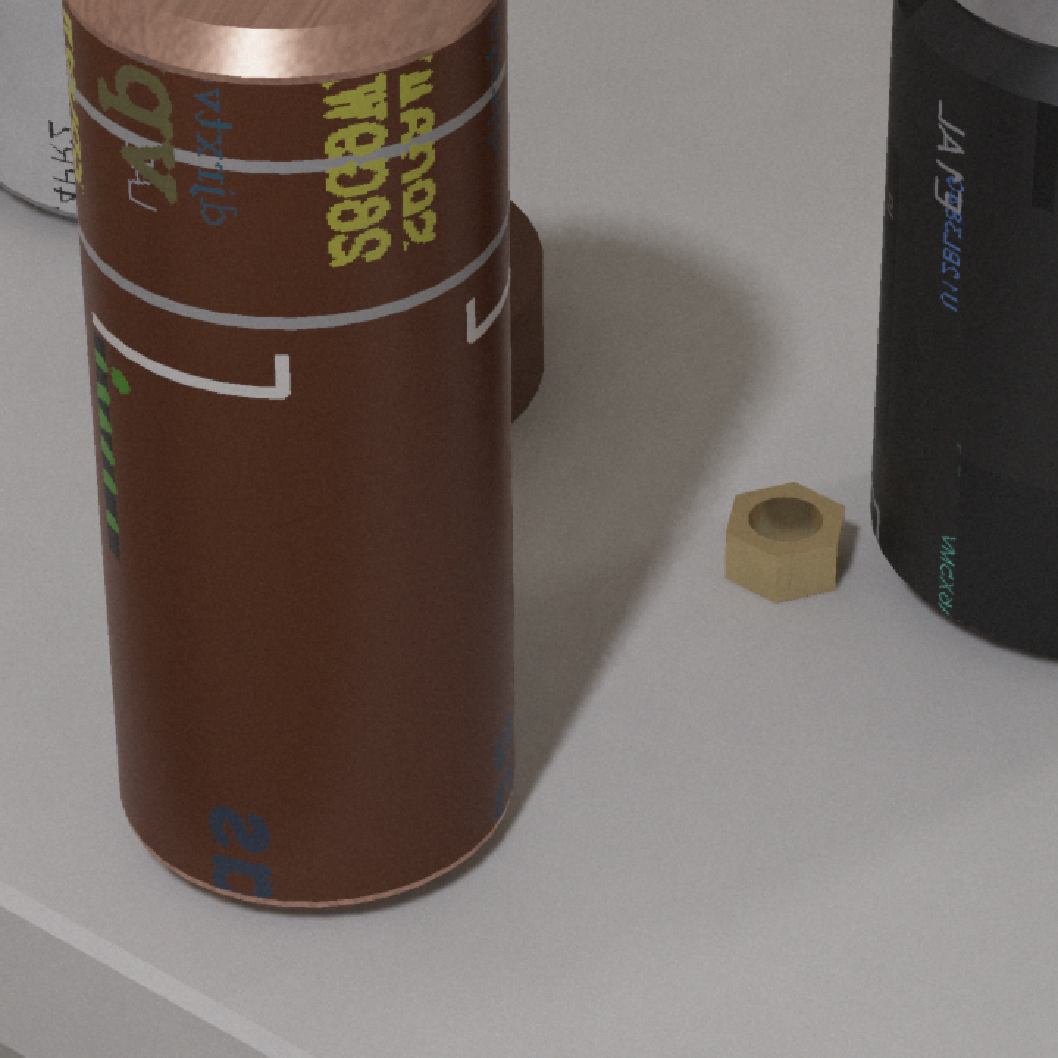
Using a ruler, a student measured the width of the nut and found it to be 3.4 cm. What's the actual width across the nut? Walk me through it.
Physical size: about 3.4 cm (given)
So the width is 3.4 cm.
